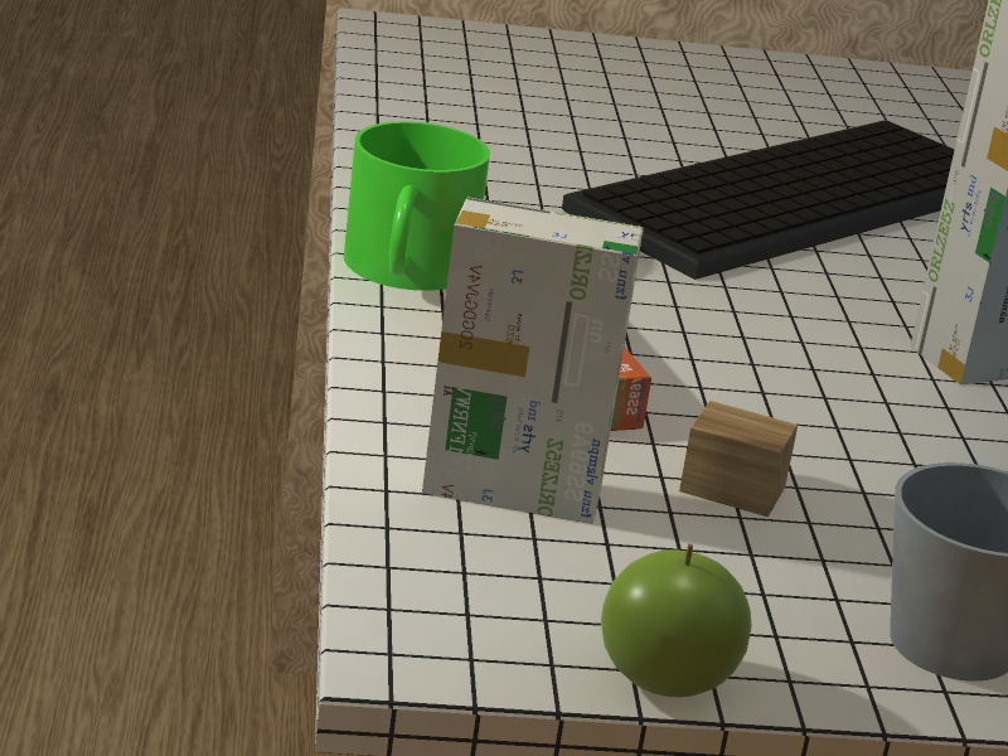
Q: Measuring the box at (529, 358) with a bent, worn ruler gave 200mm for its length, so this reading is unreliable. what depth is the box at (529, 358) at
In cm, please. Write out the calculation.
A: Actual size ≈ 15.9 cm
Edges: (503, 507), (551, 212)
Size in the image = sqrt((551 - 503)^2 + (507 - 212)^2) = 299 px
Focal length ≈ 2200 px
Depth = focal length * actual size / size in the image = 2200 * 15.9 / 299 = 117.0 cm
